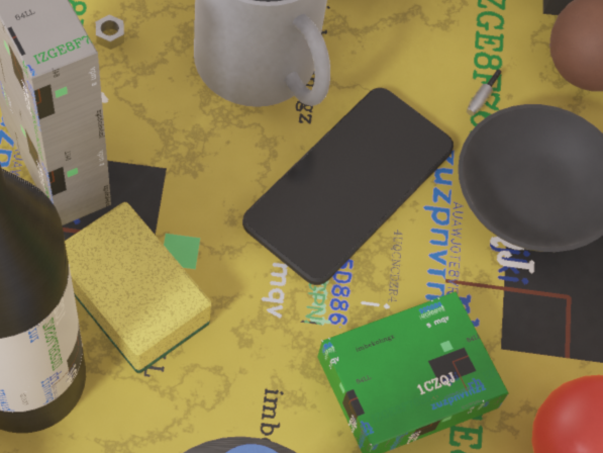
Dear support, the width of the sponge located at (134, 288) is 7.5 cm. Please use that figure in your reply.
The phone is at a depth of 103.8 cm.
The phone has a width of 8.6 cm.
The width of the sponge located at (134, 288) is 7.5 cm.
